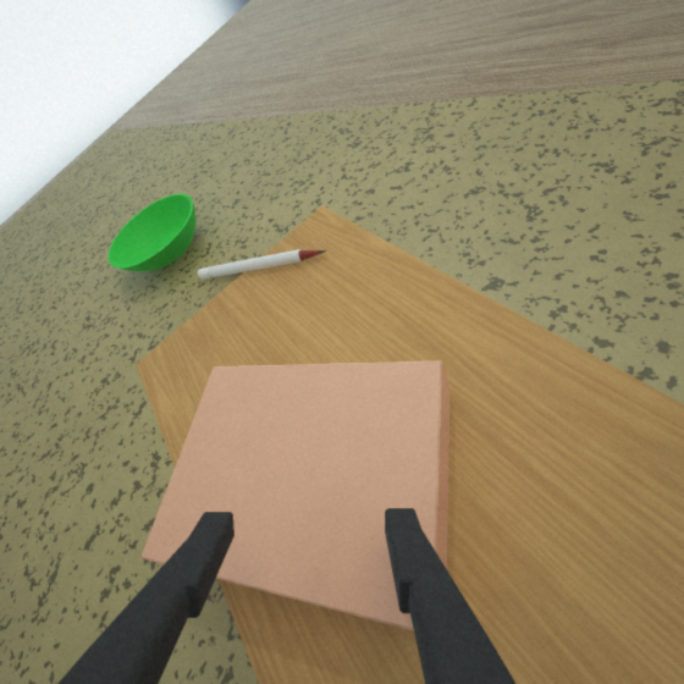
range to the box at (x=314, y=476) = 15.7cm.
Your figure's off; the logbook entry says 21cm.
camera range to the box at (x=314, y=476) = 21cm.
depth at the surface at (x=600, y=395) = 21.6cm.
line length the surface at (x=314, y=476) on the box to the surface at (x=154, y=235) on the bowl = 46.7cm.
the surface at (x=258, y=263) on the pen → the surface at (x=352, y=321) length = 14.4cm.
